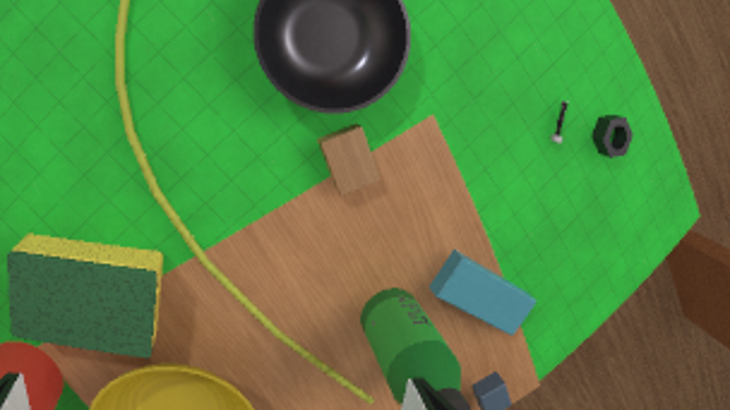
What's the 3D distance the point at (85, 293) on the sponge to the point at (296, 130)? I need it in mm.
186
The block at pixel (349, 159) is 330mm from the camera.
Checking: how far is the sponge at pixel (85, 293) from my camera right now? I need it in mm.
287
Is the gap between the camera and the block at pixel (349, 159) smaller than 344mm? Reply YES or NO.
YES
